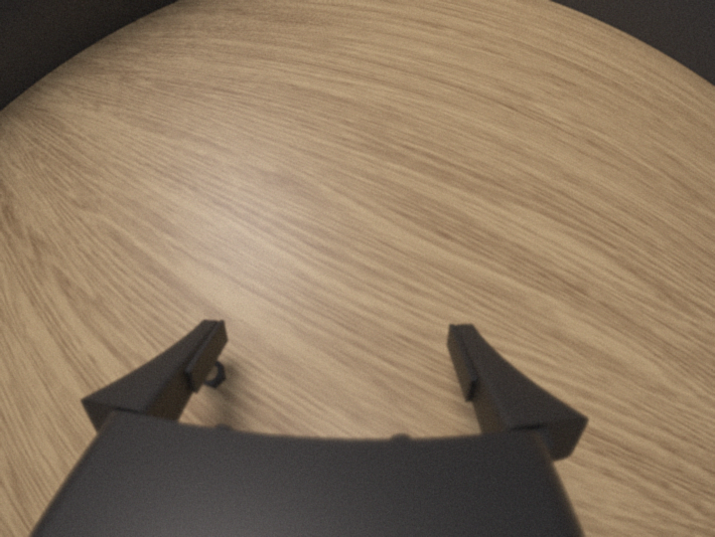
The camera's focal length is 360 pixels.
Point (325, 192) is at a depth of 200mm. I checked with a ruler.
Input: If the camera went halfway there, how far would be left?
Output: 100mm
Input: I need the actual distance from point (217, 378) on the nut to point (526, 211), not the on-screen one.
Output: Around 185mm
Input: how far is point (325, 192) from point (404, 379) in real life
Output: Around 112mm
